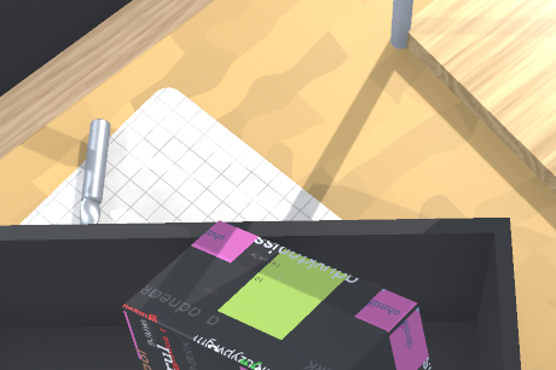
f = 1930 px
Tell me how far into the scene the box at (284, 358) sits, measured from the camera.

85.5 centimeters

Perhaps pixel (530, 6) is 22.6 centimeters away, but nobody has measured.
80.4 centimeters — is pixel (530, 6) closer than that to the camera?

no

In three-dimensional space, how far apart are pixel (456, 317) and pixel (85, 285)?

20.4 centimeters

